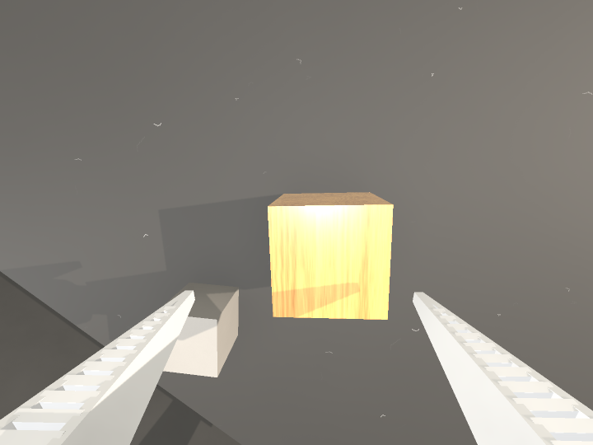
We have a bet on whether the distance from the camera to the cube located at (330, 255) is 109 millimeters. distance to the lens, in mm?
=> It's roughly 132 millimeters from the lens.
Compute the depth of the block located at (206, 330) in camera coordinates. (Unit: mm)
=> Estimated at 164 millimeters.
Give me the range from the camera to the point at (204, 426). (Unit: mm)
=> It's about 541 millimeters away.
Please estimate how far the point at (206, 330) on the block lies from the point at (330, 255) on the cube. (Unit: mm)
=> About 94 millimeters apart.
